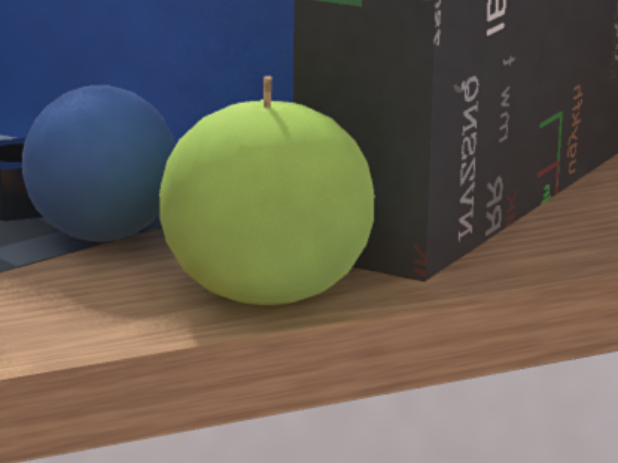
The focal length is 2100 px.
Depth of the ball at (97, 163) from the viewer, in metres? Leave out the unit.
0.733
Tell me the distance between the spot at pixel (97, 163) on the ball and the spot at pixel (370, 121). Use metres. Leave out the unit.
0.096
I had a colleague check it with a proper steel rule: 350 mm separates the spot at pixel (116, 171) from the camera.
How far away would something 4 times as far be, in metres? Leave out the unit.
1.4
